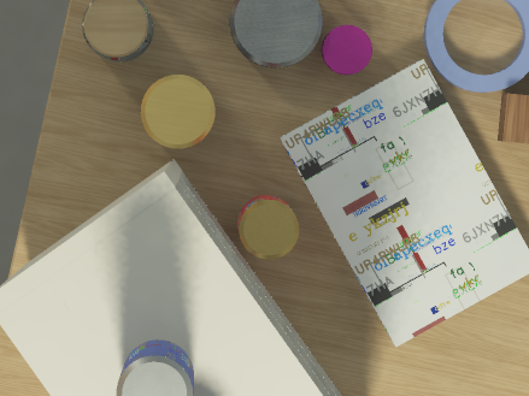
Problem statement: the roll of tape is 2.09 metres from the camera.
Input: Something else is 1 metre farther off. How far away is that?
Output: 3.09 metres
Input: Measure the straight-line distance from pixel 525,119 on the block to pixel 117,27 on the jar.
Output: 0.33 metres
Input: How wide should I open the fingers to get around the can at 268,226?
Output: 0.05 metres
